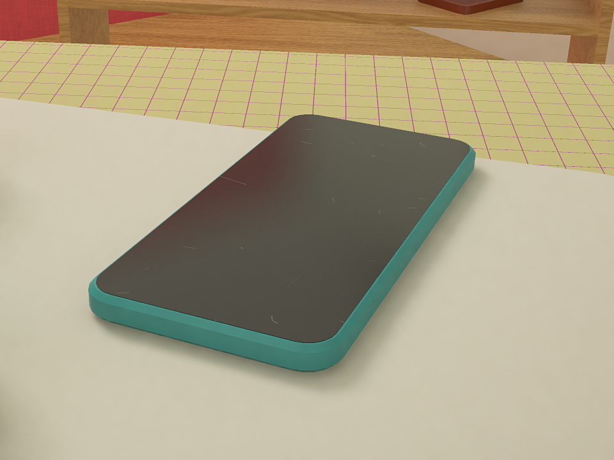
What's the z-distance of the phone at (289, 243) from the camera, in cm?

It's about 30 cm away.

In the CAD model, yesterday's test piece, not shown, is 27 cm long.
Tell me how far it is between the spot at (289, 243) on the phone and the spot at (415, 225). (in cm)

I'd say 4 cm.

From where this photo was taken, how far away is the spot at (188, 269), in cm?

28 cm.

